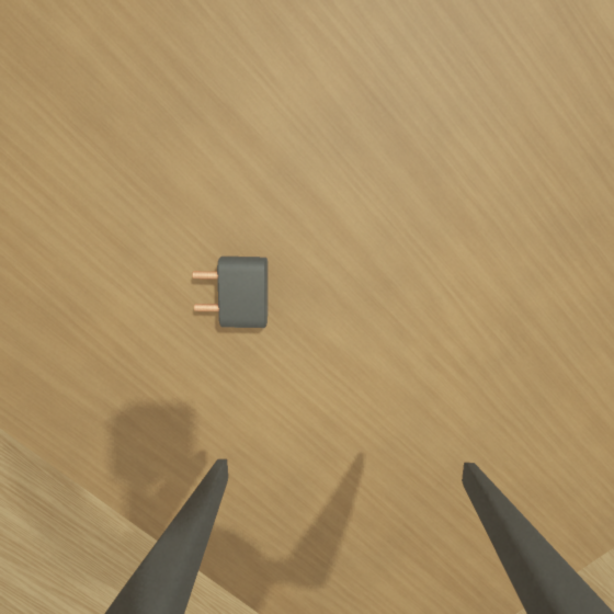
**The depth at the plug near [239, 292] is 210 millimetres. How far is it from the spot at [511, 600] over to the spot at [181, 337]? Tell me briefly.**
Straight line: 319 millimetres.

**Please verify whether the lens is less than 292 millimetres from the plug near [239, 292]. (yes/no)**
Yes.

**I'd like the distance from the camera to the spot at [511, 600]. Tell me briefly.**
297 millimetres.

